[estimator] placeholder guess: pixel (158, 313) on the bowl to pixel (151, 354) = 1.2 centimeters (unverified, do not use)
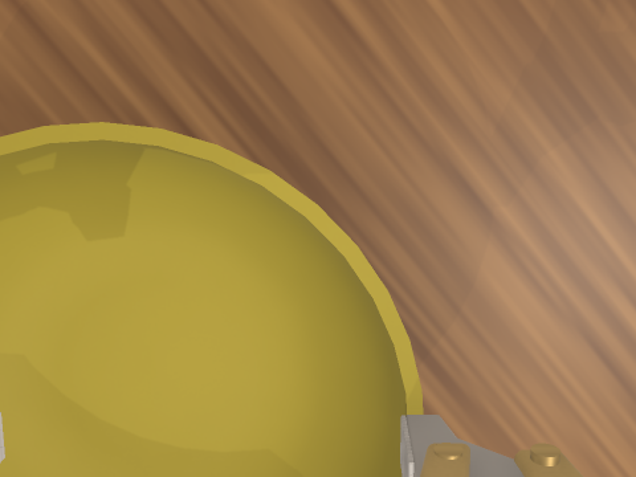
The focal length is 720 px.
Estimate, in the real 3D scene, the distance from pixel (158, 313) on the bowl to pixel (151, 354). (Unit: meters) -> Looks like 0.01 meters.
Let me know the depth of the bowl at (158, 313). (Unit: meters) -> Maybe 0.161 meters.
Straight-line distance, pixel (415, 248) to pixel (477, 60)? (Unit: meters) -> Just about 0.043 meters.
